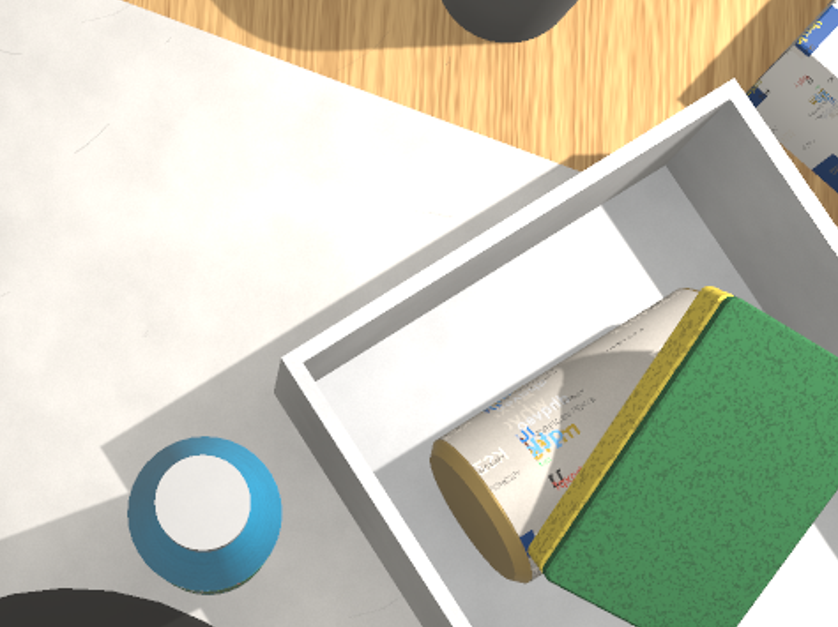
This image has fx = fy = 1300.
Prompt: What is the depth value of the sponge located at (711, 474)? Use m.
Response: 0.45 metres

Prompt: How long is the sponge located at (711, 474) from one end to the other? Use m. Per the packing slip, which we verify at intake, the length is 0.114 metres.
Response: 0.114 metres

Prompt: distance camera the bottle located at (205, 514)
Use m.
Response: 0.408 metres

